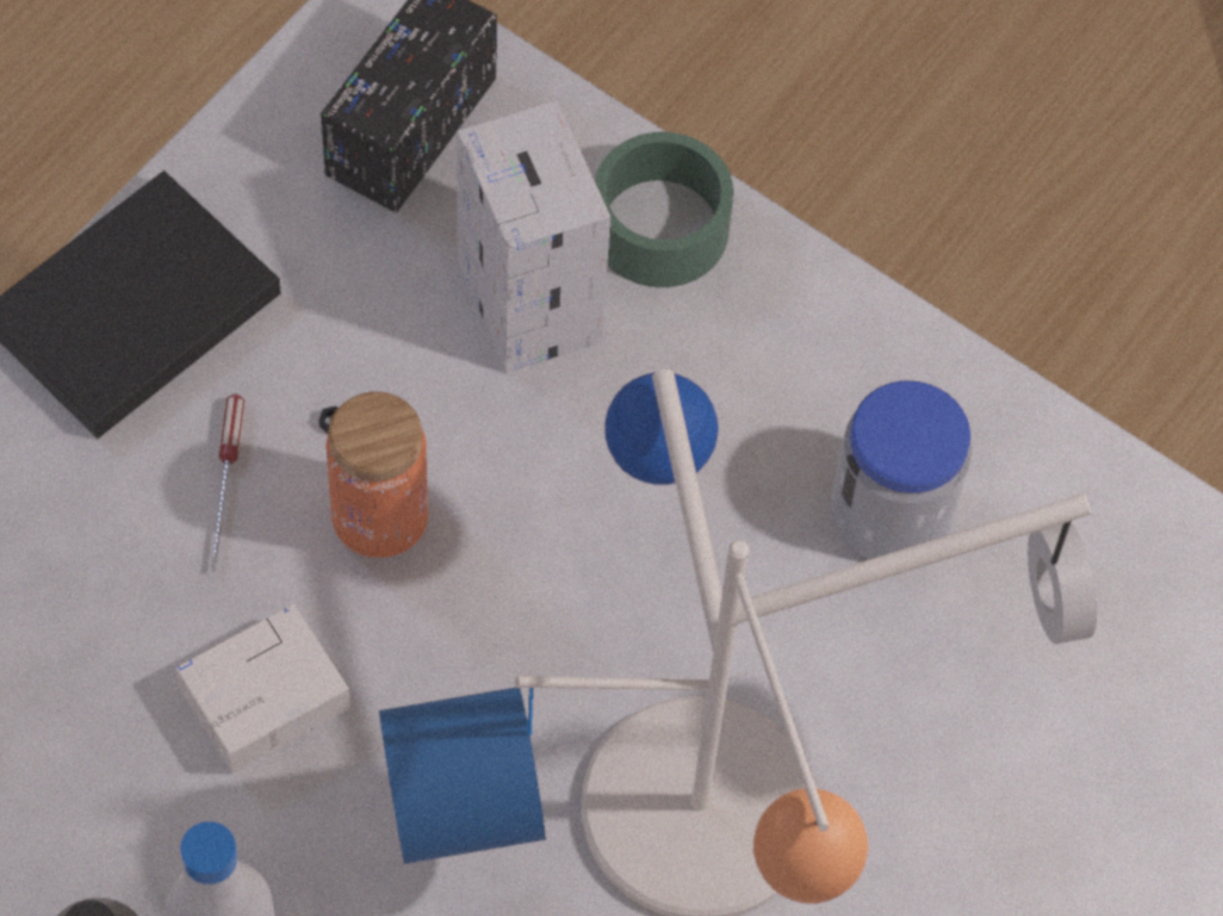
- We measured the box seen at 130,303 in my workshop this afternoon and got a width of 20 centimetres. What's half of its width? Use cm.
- 10 centimetres
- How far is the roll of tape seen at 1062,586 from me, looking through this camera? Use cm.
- About 228 centimetres
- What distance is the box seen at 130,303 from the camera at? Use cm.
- About 275 centimetres
